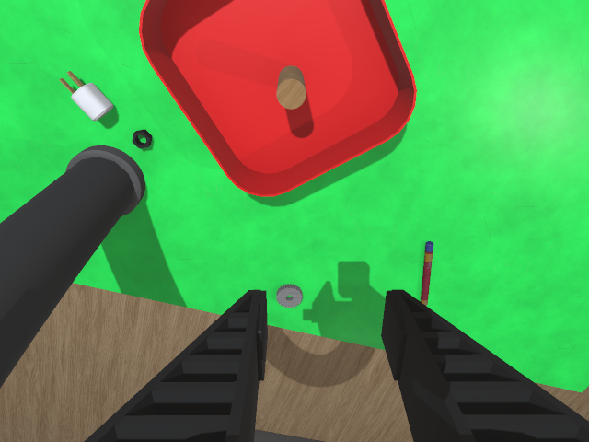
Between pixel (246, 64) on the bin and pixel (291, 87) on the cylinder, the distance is 9.6 cm.
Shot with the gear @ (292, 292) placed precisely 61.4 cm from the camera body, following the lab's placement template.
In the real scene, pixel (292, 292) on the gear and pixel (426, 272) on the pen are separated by 20.3 cm, point to point.
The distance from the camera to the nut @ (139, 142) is 50.5 cm.
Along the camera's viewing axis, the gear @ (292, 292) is 61.4 cm out.
